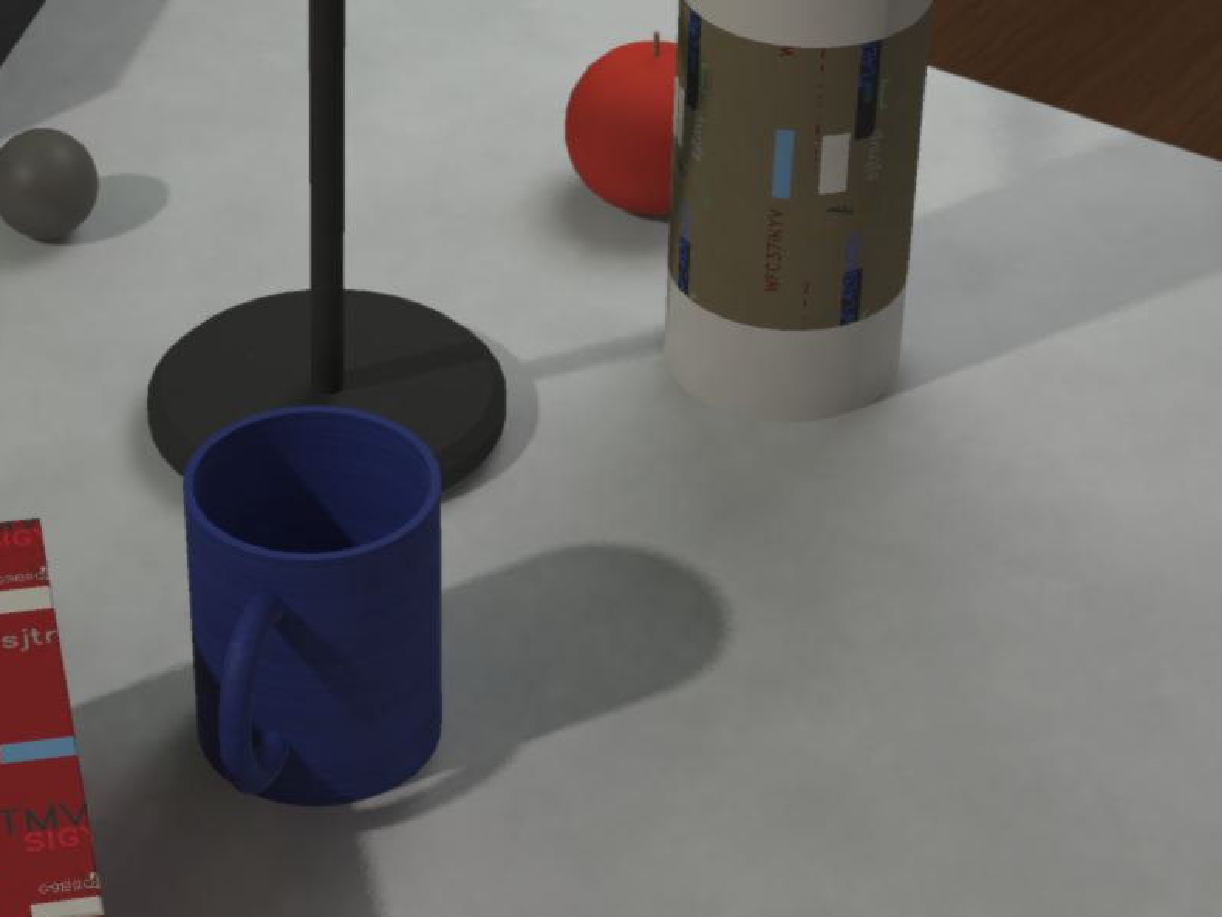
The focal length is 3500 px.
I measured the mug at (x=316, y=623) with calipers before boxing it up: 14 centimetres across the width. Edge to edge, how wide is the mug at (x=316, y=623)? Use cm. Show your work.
Physical size = 14.0 cm (given)
Answer: 14.0 cm
